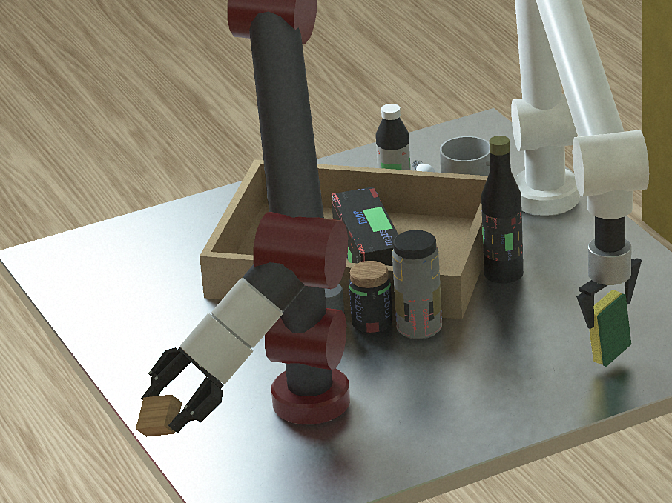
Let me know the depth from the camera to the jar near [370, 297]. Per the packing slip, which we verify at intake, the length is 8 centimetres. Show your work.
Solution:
Physical span = 8.0 cm, as given
Edge pixels: (368, 260), (372, 332)
Span in the image = sqrt((372 - 368)**2 + (332 - 260)**2) = 72 px
Focal length ~ 2490 px
Distance = focal length * physical span / span in the image = 2490 * 8.0 / 72 = 276.7 cm
